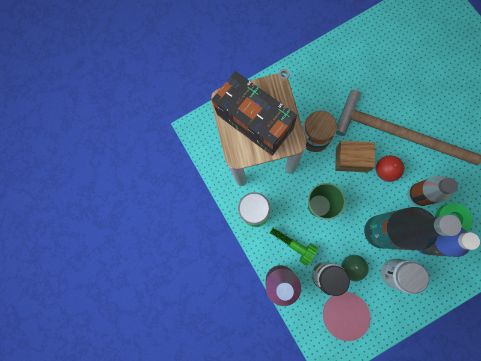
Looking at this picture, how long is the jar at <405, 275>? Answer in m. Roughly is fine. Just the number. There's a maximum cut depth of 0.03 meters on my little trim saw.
0.1
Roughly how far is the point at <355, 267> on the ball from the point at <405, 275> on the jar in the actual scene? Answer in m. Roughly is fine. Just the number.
0.1
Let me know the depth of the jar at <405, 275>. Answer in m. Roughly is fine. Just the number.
0.68
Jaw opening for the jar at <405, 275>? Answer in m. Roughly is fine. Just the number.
0.06
